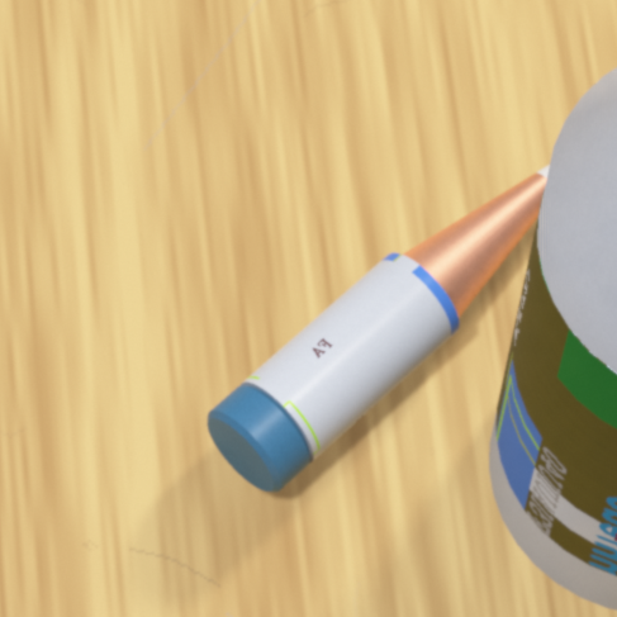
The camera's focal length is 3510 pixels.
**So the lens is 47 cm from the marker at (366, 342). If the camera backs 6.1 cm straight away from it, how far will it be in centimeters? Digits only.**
53.1

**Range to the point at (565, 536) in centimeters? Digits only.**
45.7

